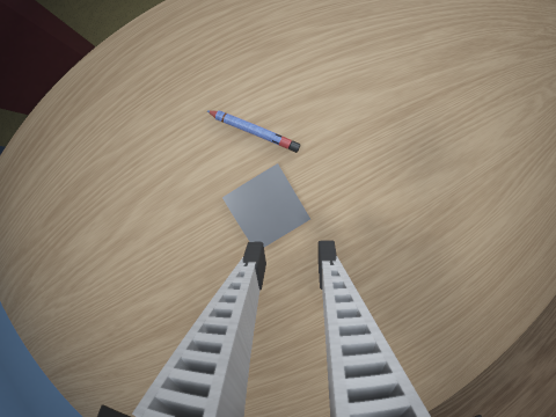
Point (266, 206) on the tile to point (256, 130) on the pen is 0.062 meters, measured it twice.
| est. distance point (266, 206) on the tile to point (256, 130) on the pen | 0.062 meters |
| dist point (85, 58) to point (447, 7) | 0.424 meters |
